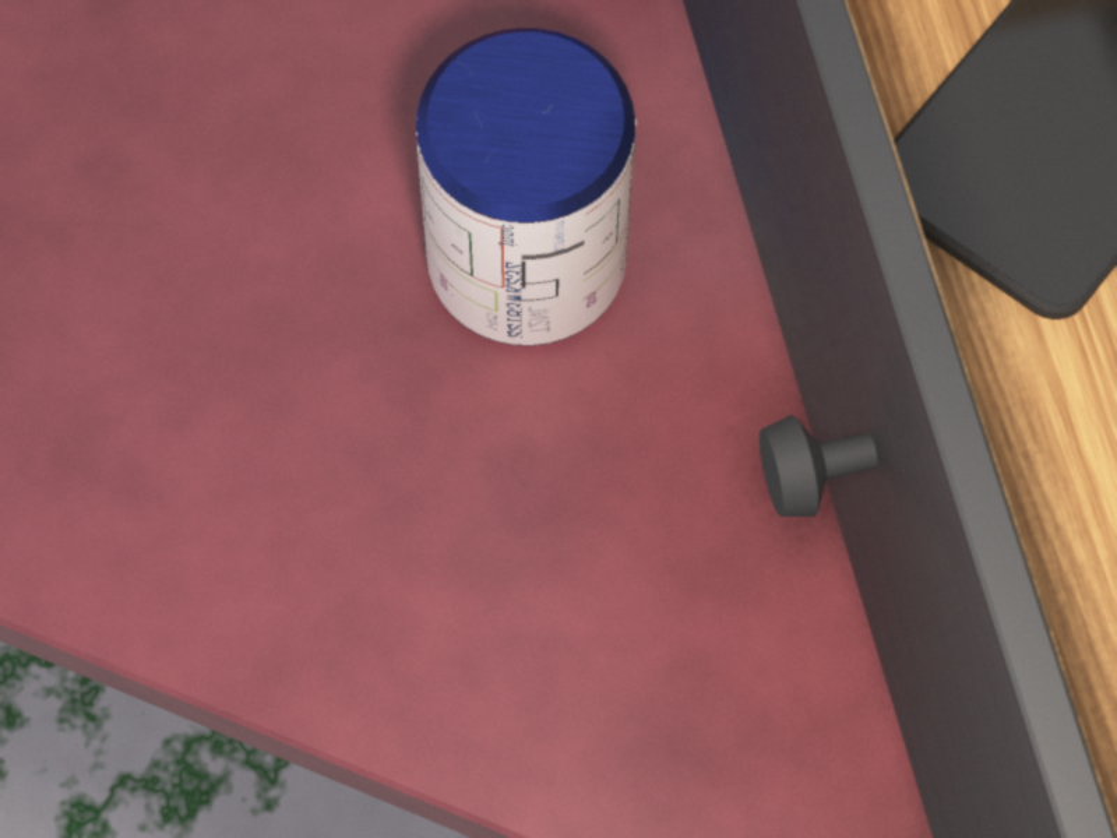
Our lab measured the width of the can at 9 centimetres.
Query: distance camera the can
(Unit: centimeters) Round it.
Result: It's 113 centimetres away.
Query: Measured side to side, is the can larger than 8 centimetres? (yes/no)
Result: Yes.
